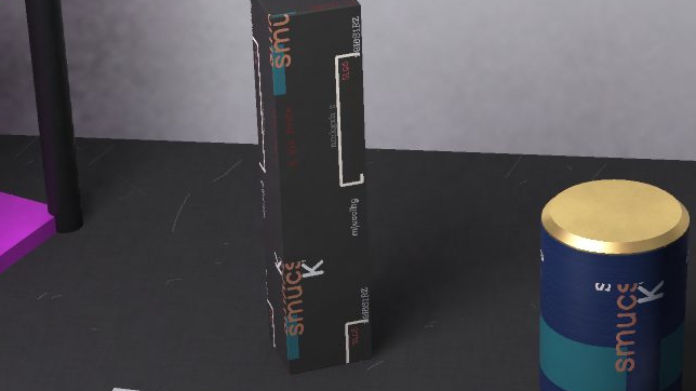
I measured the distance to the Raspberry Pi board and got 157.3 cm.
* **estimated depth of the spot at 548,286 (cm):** 118.7
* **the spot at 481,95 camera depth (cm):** 151.2
